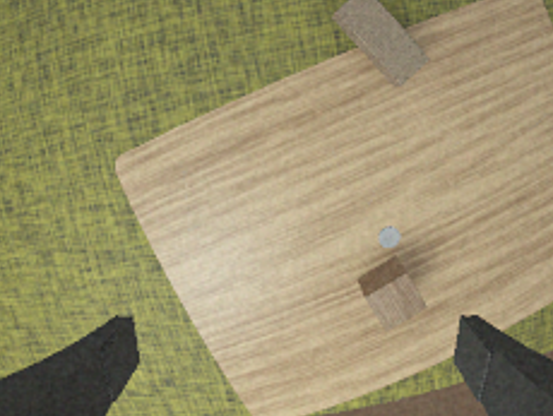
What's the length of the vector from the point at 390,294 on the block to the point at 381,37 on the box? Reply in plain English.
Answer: Close to 200 mm.
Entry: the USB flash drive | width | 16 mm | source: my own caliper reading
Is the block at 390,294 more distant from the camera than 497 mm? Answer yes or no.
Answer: no
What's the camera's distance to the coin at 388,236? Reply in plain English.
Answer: It's 346 mm away.
